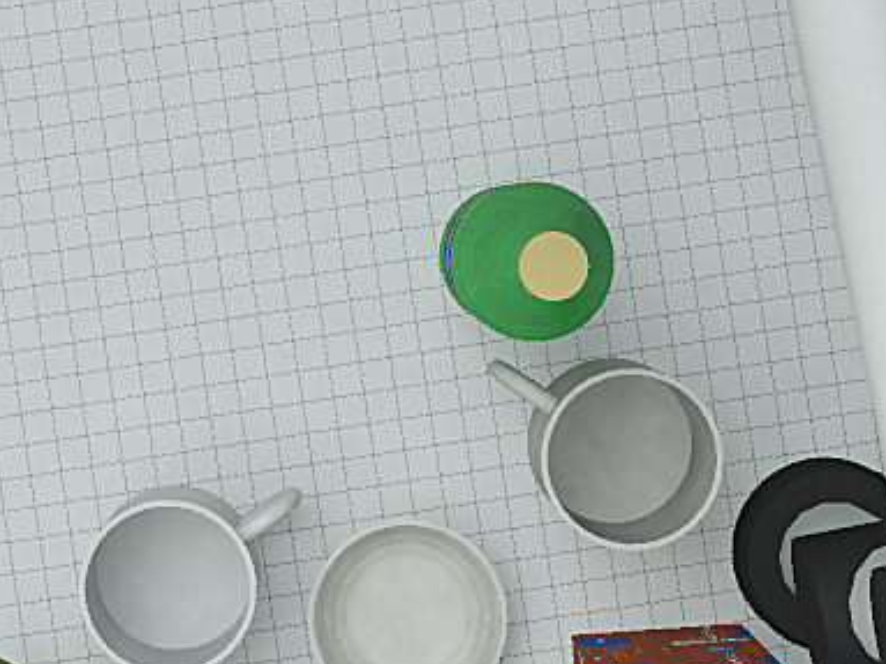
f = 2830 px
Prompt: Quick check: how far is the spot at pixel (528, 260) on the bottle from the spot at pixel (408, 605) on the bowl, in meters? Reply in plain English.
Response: 0.36 meters or so.

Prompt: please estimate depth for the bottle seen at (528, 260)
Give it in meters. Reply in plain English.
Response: Close to 1.23 meters.

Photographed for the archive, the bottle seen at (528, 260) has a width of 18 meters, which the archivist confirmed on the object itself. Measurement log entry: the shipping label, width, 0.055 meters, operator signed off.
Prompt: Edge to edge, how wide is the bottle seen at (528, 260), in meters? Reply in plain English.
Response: That 18 meters doesn't fit this picture. I'd estimate 0.08 meters.

